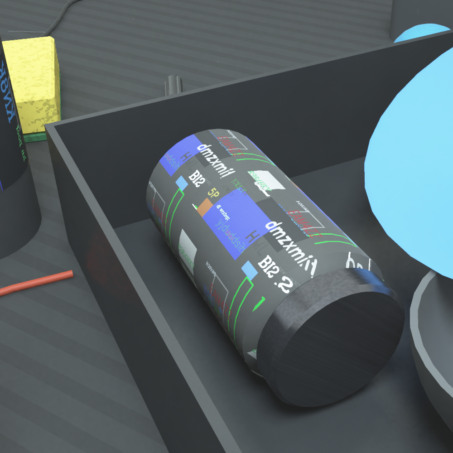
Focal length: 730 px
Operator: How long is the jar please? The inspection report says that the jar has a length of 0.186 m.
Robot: 0.186 m
